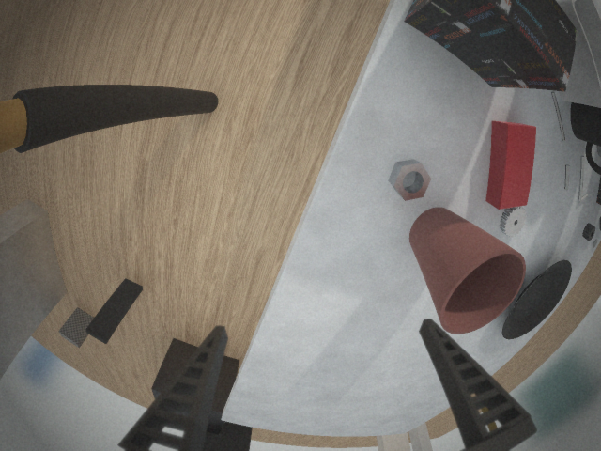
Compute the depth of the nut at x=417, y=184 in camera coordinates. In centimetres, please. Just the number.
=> 20.8
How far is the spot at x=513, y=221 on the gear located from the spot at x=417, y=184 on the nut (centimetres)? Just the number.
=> 15.1
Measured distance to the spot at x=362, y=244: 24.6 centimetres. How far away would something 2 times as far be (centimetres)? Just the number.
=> 49.2
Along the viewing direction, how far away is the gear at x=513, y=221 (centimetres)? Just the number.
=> 21.8
